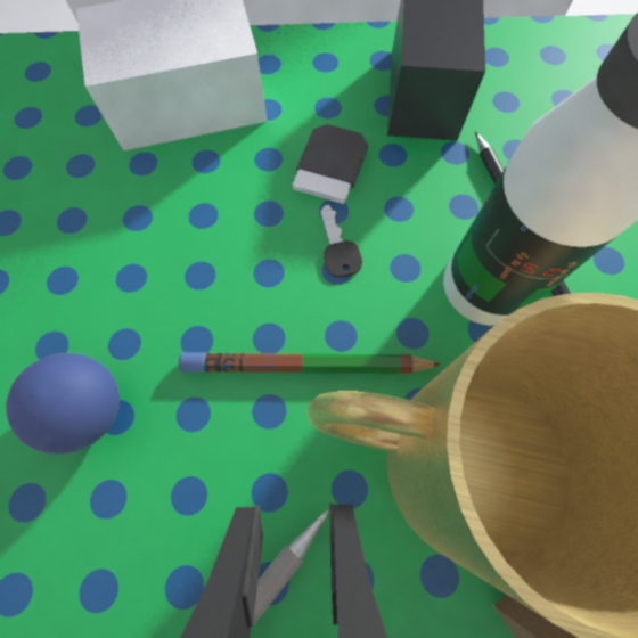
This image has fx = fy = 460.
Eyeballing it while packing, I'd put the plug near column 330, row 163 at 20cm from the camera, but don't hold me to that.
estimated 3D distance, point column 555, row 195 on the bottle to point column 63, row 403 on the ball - 19cm
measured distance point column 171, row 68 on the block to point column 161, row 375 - 15cm
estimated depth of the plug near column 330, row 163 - 26cm
